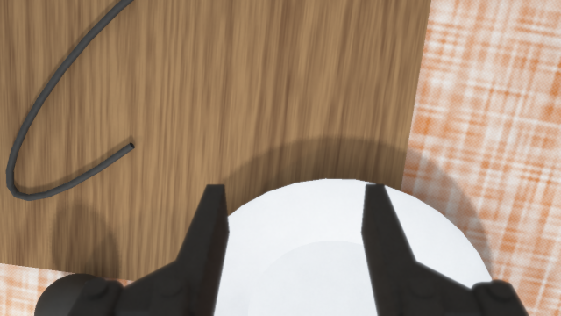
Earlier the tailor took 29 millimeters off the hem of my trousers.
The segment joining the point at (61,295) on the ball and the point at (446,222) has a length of 211 millimeters.
